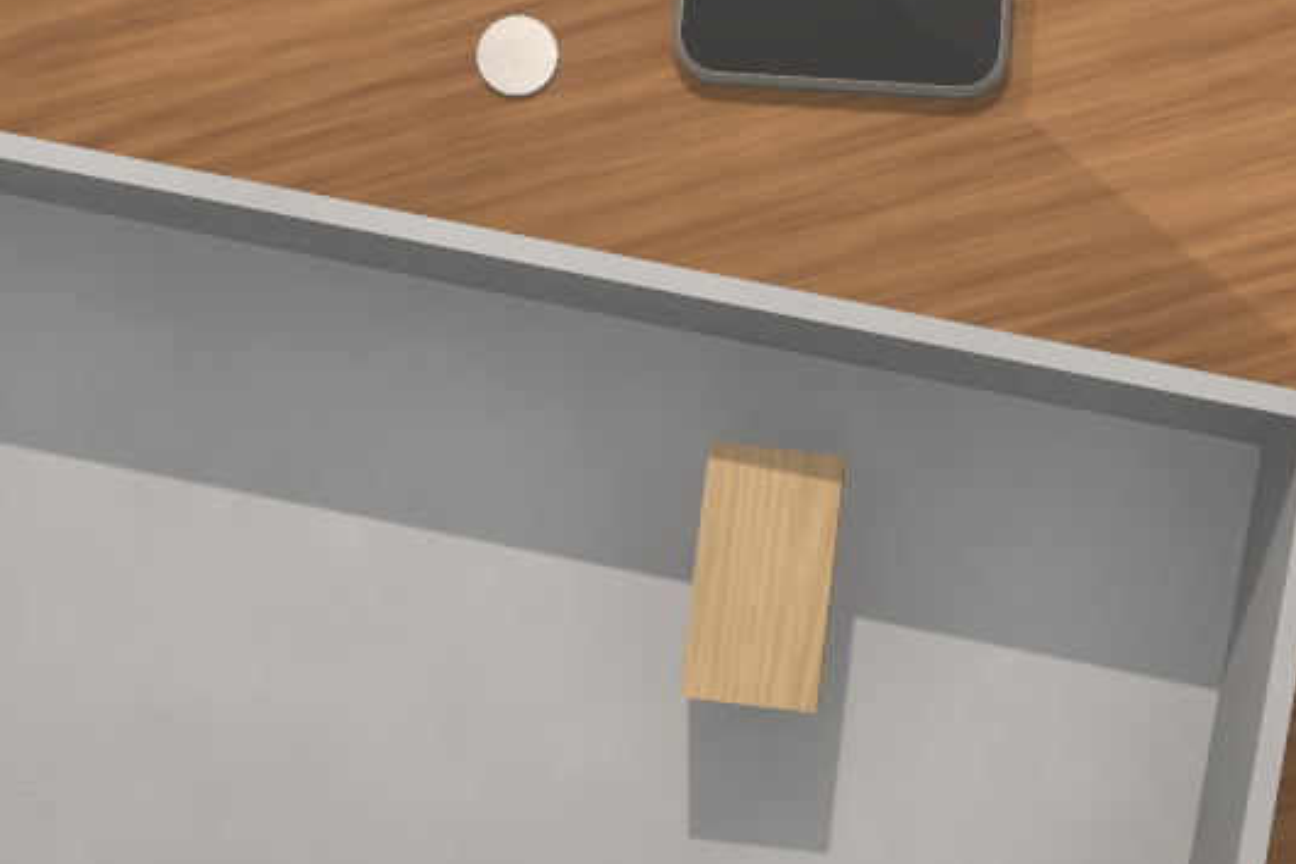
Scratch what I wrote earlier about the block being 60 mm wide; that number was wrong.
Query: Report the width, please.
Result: 27 mm
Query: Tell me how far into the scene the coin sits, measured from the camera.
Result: 653 mm
